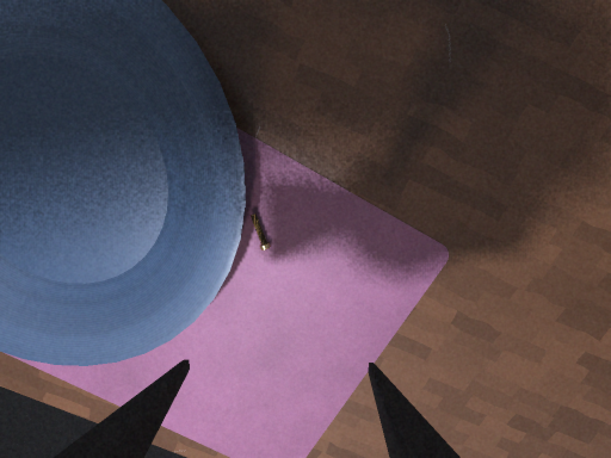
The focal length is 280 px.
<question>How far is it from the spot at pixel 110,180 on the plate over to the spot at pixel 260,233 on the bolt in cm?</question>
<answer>about 8.9 cm</answer>
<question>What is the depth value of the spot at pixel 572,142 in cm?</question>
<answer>about 14.9 cm</answer>
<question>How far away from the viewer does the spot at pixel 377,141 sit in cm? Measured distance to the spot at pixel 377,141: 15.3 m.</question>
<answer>That 15.3 m doesn't fit this picture. I'd estimate 15.3 cm.</answer>
